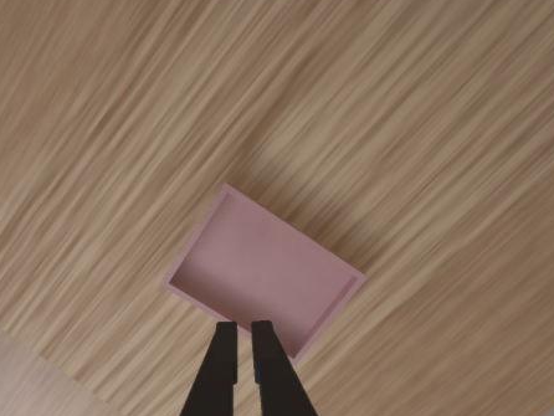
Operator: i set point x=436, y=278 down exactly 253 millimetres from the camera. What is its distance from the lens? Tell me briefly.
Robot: The camera is 253 millimetres from point x=436, y=278.
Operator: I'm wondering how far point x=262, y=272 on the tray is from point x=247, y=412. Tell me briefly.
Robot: It comes to 114 millimetres.
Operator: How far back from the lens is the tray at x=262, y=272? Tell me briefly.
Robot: Depth: 236 millimetres.
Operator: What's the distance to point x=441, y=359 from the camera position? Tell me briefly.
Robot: The camera is 264 millimetres from point x=441, y=359.
